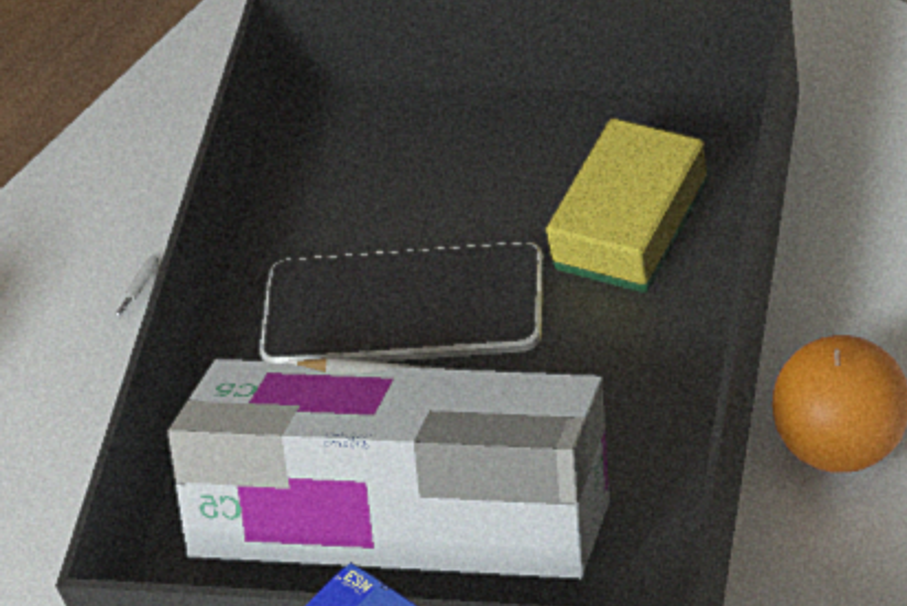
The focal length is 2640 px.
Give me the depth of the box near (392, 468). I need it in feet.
4.1 feet
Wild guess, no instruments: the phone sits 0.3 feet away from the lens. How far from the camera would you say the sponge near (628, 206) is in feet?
4.6 feet
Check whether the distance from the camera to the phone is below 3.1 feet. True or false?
false
